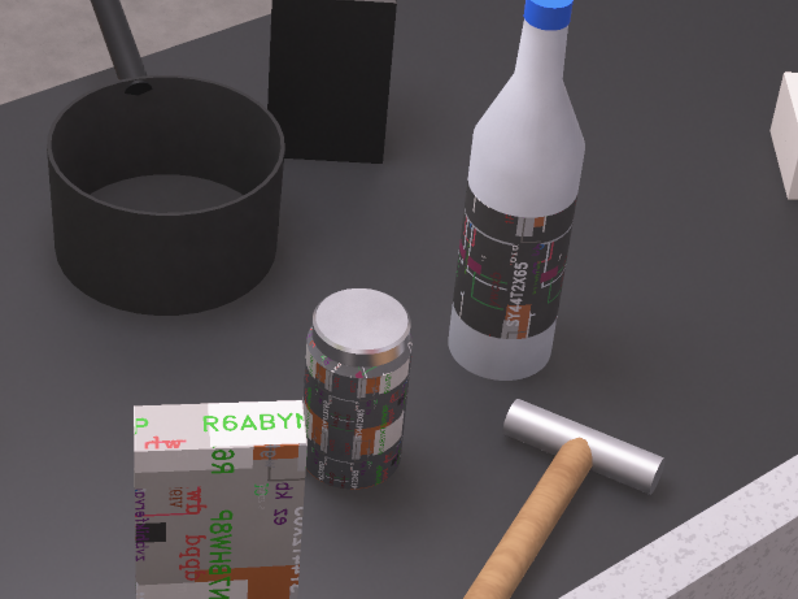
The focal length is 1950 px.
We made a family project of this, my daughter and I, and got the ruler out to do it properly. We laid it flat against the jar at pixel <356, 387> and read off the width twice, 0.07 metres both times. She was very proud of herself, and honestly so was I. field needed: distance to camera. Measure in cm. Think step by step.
Real size = 7.0 cm (as stated)
Edge pixels: (304, 385), (406, 392)
Apparent size = sqrt((406 - 304)^2 + (392 - 385)^2) = 102 px
Distance from the camera = focal length * real size / apparent size = 1950 * 7.0 / 102 = 133.8 cm
